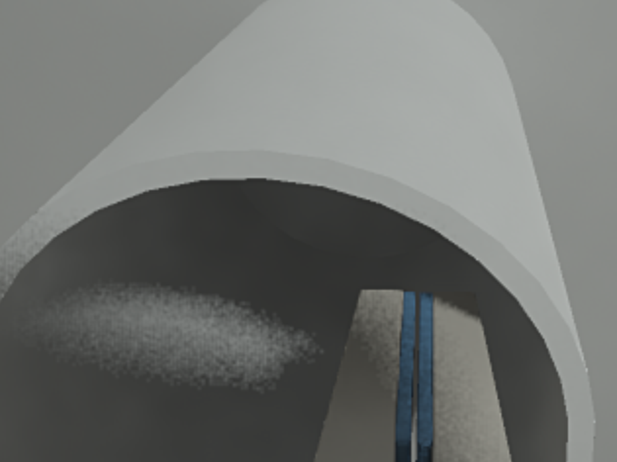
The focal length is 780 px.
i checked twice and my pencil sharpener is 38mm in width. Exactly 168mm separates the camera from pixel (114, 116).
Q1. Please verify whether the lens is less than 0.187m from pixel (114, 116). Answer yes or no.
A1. yes

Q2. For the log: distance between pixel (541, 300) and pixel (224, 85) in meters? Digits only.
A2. 0.041

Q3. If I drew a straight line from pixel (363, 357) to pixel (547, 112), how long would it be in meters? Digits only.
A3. 0.097

